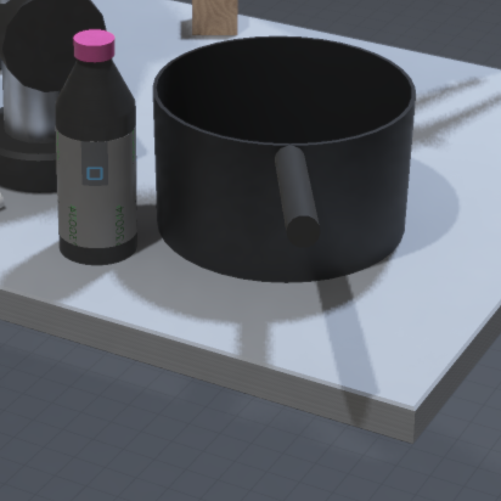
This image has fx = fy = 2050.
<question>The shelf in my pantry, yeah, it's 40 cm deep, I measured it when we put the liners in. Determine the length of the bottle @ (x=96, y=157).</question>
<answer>18 cm.</answer>
